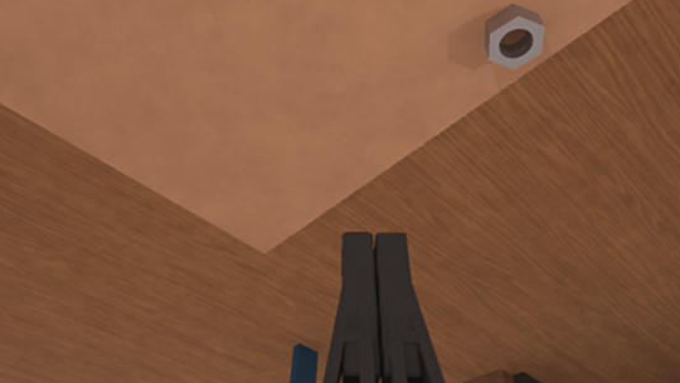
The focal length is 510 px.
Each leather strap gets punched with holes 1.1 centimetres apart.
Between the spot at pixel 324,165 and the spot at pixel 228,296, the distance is 167 centimetres.
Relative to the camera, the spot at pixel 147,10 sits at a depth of 40 centimetres.
